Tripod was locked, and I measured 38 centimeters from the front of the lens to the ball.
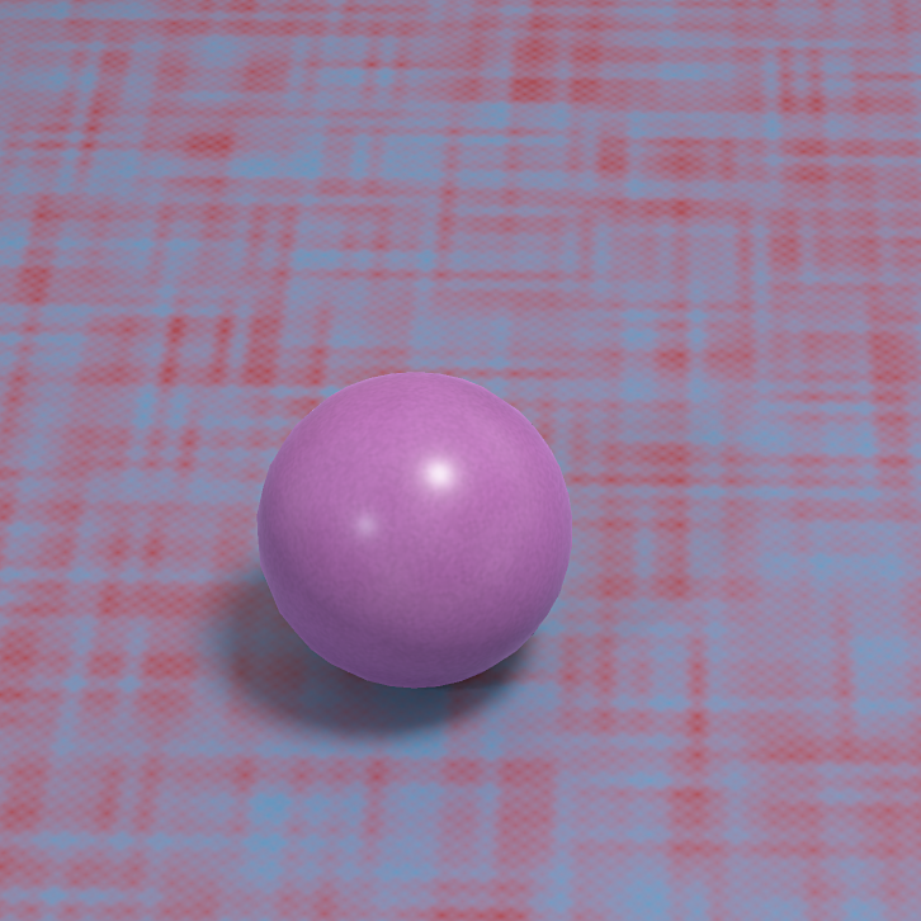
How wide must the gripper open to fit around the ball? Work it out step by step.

Depth ≈ 38.0 cm (from the question)
Edge pixels: (258, 529), (571, 529)
Apparent size = 571 - 258 = 313 px
Focal length ≈ 3550 px
Physical size = depth · apparent size / focal length = 38.0 · 313 / 3550 = 3.4 cm
